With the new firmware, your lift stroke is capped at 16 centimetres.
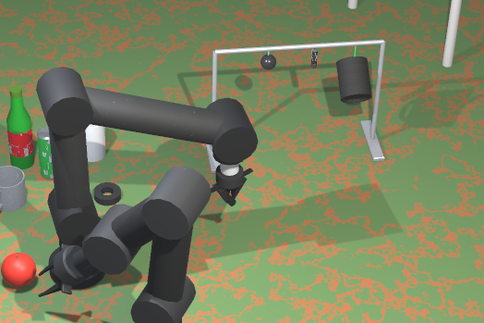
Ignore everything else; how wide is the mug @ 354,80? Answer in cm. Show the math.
Depth ≈ 363.4 cm
Edges: (338, 81), (368, 77)
Size in the image = √((368 - 338)² + (81 - 77)²) = 30 px
Focal length ≈ 1450 px
Actual size = depth × size in the image / focal length = 363.4 × 30 / 1450 = 7.5 cm
